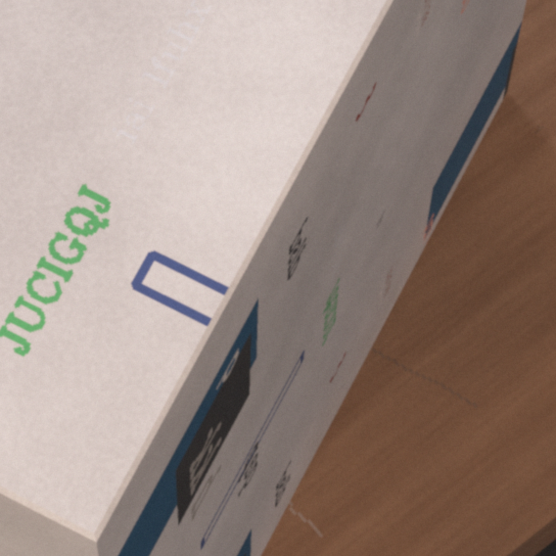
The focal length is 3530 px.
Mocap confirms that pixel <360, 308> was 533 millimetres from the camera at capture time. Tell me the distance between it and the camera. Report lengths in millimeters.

Depth: 533 millimetres.

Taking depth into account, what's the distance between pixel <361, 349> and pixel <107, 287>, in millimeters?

Straight line: 162 millimetres.

